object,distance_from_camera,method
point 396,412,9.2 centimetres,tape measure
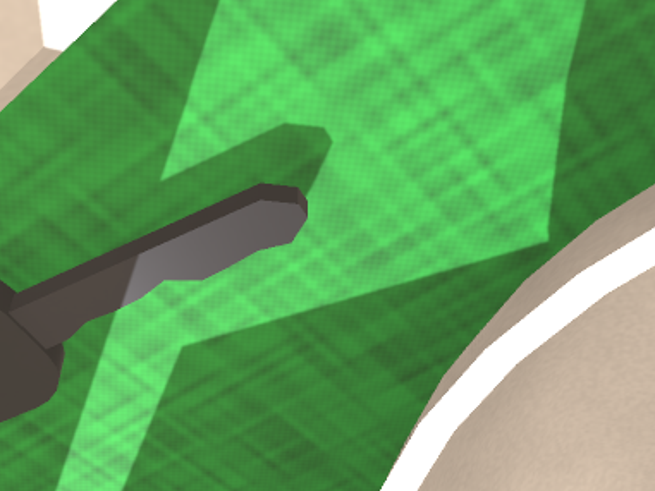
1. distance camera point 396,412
9.2 centimetres
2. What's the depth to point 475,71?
6.8 centimetres
